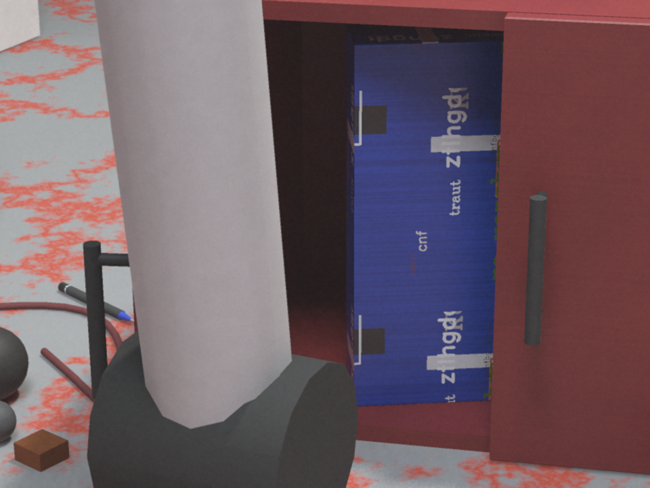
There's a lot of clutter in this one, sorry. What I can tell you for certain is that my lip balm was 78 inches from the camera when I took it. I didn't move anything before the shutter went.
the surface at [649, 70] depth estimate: 44 inches
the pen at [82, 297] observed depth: 59 inches
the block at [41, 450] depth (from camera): 48 inches
